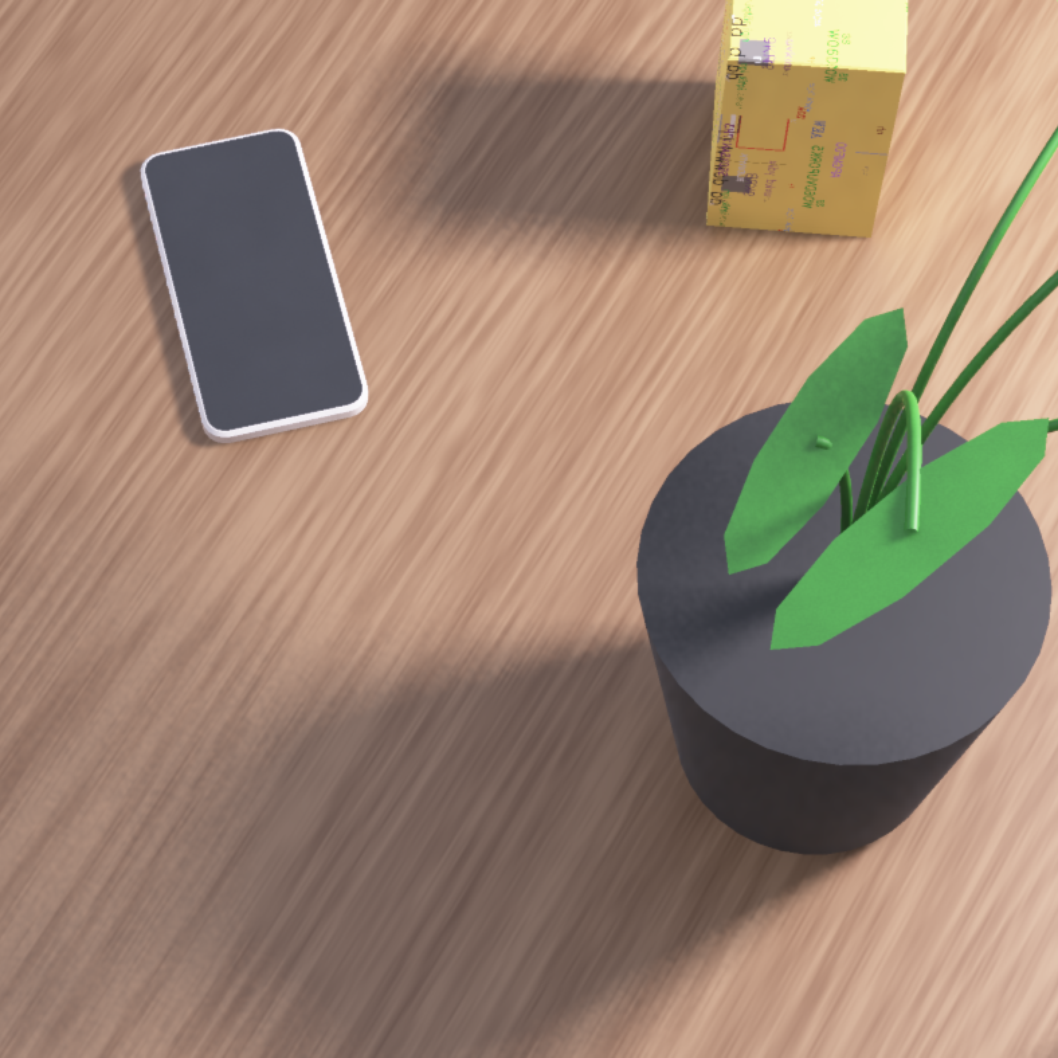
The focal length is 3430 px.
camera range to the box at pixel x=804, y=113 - 5 feet
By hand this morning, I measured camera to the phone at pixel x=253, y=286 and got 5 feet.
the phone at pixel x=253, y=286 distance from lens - 5 feet
